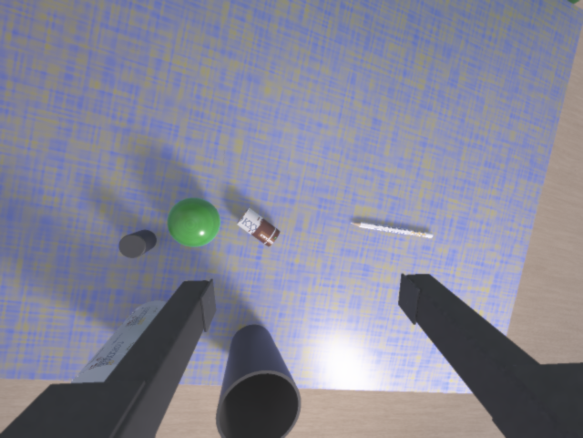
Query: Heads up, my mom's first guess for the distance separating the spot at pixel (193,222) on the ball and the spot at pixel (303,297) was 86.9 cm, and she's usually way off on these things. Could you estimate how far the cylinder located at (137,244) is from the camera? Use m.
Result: 0.262 m
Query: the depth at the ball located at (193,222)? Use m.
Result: 0.257 m
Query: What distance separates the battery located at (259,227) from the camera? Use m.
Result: 0.304 m
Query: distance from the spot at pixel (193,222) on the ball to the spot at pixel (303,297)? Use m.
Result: 0.187 m
